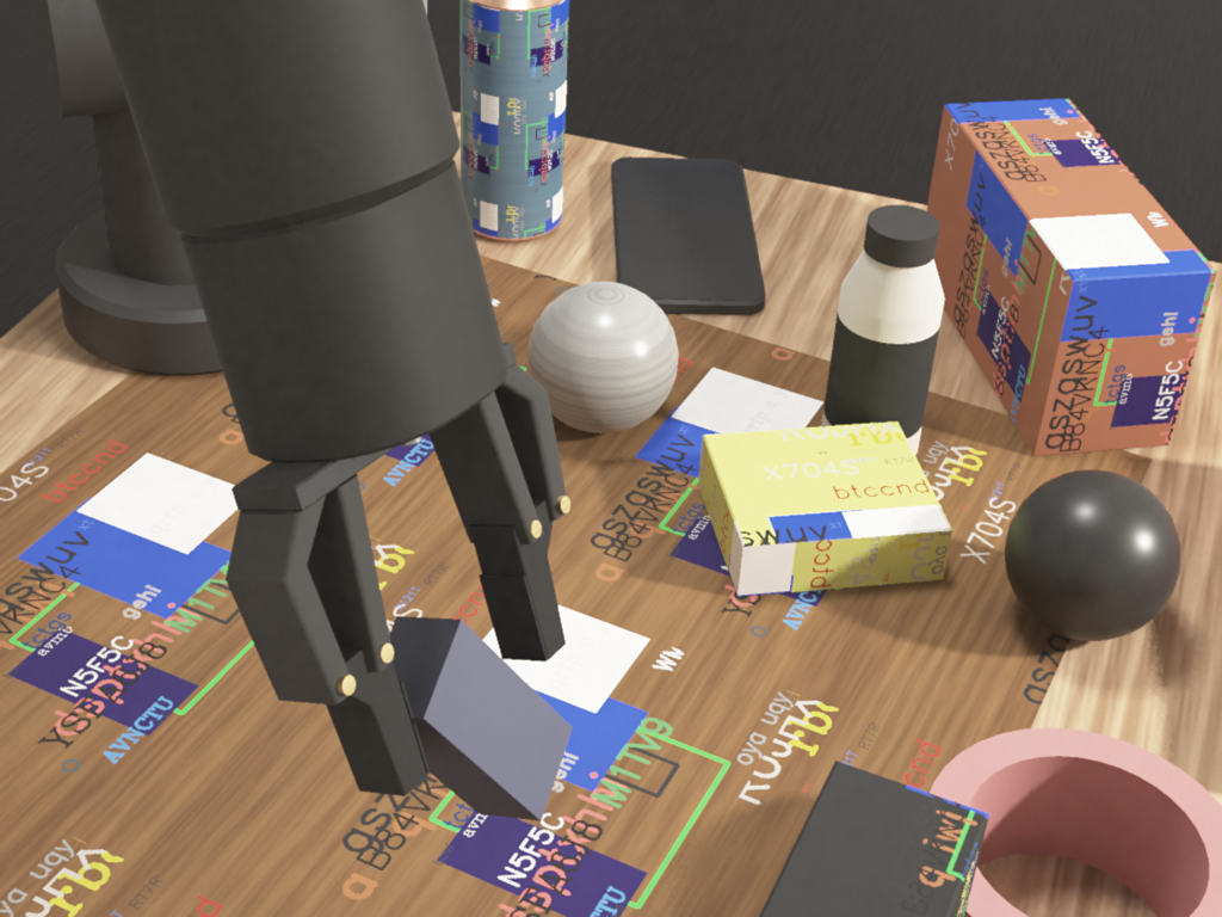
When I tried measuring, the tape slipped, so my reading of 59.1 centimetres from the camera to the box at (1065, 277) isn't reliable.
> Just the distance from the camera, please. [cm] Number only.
78.3
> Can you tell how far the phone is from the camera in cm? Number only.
95.9
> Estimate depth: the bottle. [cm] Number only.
77.2
